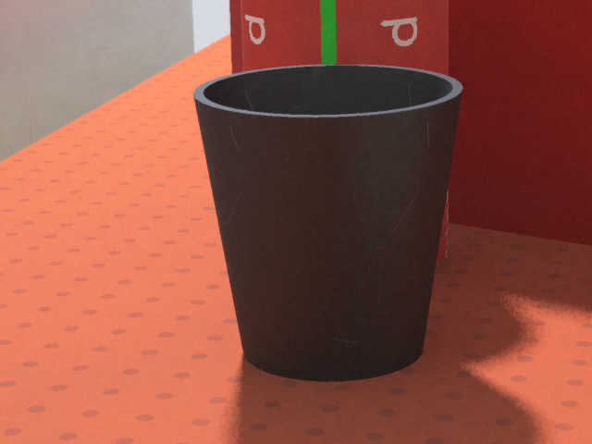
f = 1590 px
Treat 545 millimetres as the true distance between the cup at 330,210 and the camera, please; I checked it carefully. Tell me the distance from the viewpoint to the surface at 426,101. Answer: about 601 millimetres
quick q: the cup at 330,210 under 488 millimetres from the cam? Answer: no
